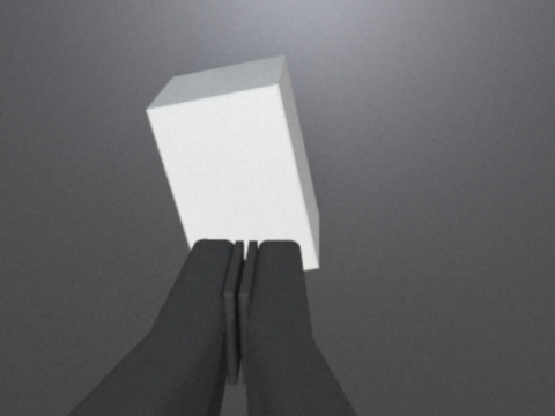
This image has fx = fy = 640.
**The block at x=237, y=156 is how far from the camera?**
Close to 190 millimetres.

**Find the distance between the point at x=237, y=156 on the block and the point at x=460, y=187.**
Approximately 90 millimetres.

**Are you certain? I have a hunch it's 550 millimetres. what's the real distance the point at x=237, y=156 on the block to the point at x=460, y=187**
Somewhere around 90 millimetres.

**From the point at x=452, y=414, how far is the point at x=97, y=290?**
161 millimetres or so.

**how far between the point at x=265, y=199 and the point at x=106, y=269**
93 millimetres or so.

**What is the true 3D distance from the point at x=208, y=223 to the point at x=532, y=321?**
Around 143 millimetres.

